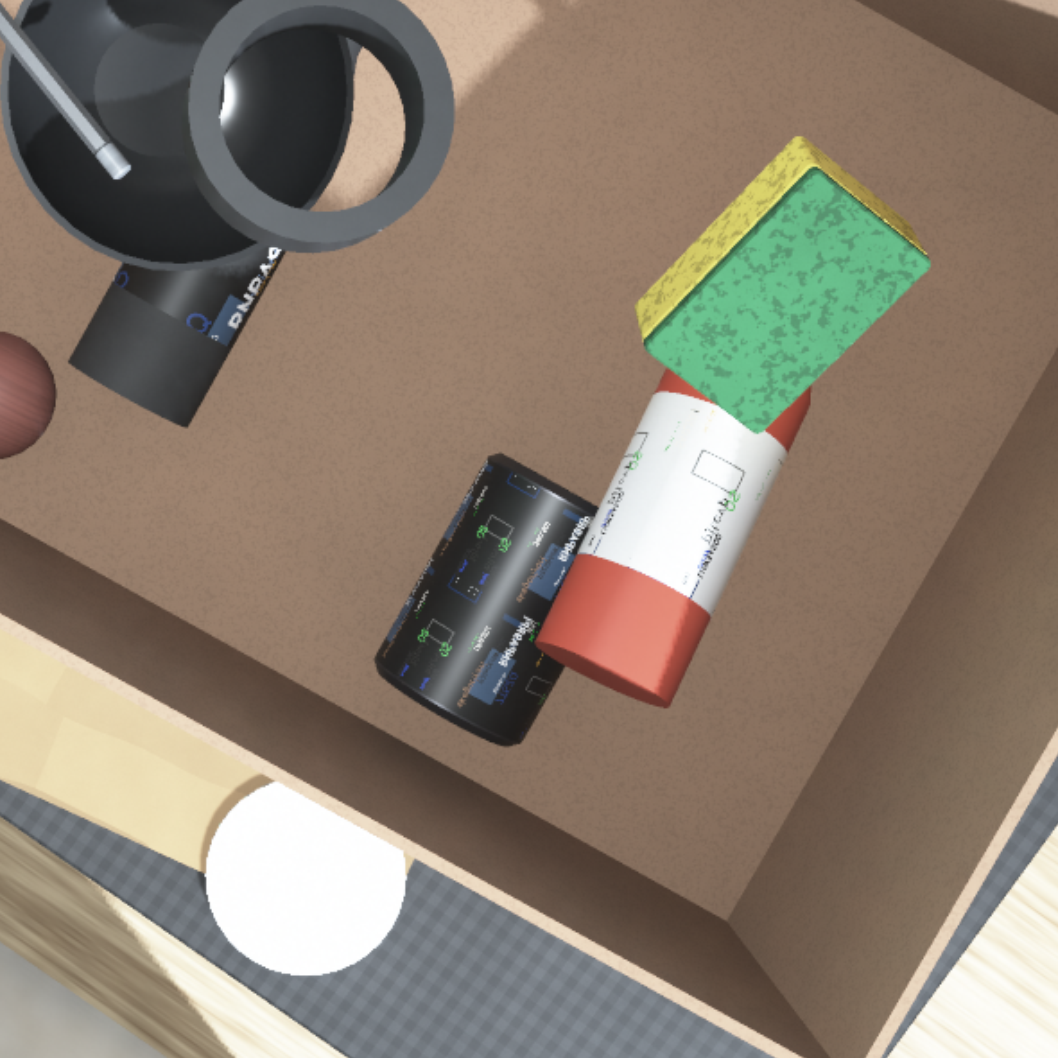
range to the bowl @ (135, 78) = 91.6cm.
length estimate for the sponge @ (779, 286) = 9.7cm.
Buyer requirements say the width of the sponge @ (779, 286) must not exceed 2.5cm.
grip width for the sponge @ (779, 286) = 6.9cm.
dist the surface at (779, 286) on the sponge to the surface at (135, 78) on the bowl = 27.4cm.
